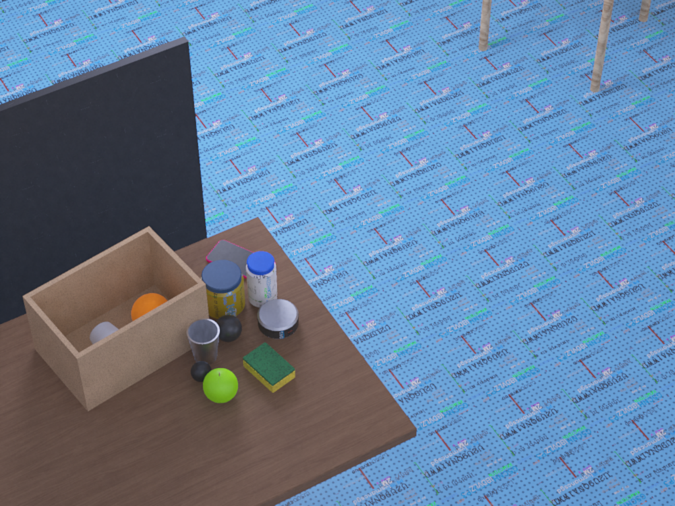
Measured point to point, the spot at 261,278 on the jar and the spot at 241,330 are 0.11 m apart.
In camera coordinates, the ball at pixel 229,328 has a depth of 3.21 m.
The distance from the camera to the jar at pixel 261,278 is 3.24 m.
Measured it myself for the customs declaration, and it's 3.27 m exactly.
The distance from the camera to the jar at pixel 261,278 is 3.27 m.
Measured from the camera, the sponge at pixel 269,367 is 3.21 m away.
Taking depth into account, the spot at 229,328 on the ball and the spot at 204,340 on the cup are 0.06 m apart.
